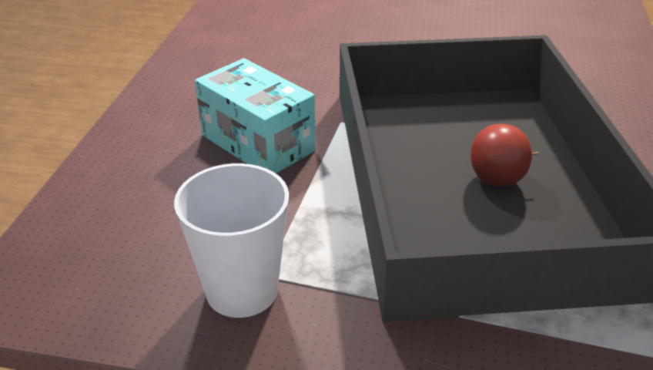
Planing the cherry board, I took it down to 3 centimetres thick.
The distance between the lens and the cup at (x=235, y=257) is 54.5 centimetres.
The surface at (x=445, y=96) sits 89.3 centimetres from the camera.
